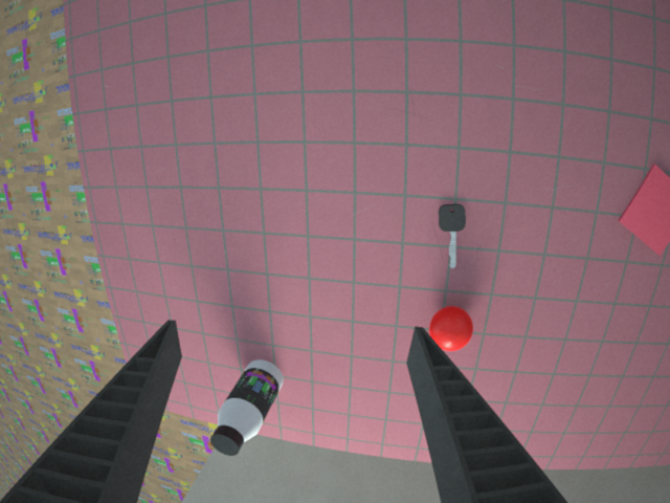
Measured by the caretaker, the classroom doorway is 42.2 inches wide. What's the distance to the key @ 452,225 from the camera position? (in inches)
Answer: ~13.5 inches.
